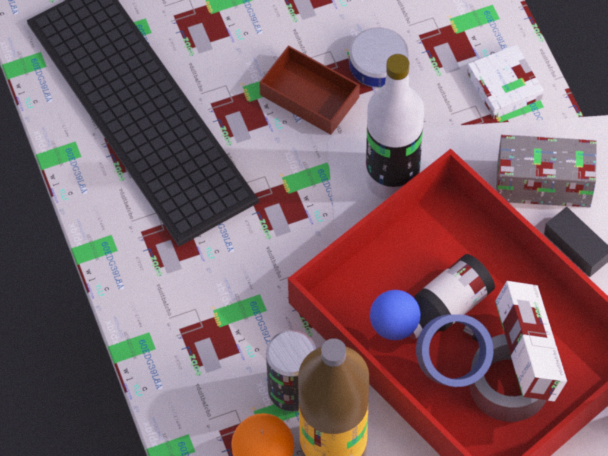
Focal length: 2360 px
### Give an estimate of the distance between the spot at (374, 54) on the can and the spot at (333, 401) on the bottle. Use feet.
2.2 feet.

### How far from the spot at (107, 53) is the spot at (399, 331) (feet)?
2.1 feet.

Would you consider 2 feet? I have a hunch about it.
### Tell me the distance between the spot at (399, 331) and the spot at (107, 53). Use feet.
2.1 feet.

